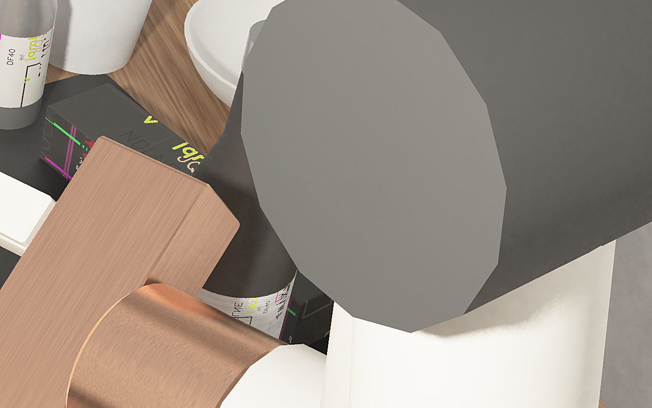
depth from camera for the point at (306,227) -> 611 mm.
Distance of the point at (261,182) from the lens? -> 619 mm.
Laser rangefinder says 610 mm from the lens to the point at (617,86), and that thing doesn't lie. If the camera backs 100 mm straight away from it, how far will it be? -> 710 mm.
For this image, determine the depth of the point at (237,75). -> 1338 mm.
